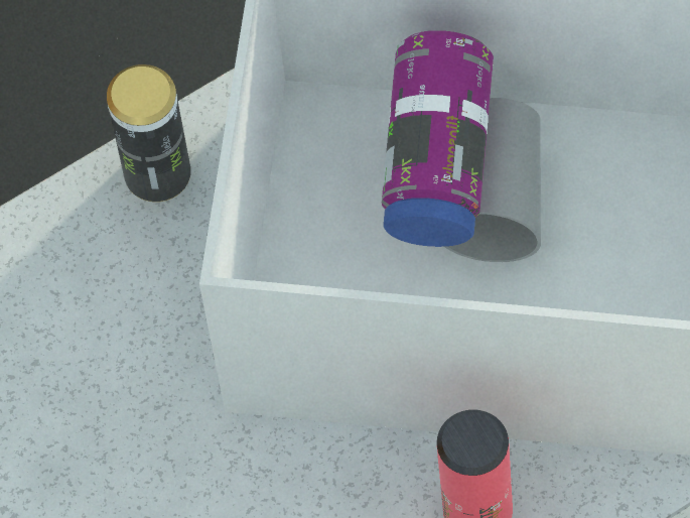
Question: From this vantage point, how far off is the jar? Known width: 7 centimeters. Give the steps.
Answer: Physical size = 7.0 cm (your figure)
Endpoints: (388, 134), (485, 143)
Size in pixels = sqrt((485 - 388)^2 + (143 - 134)^2) = 97 px
Focal length ≈ 4260 px
Distance from the camera = focal length * physical size / size in pixels = 4260 * 7.0 / 97 = 307.4 cm
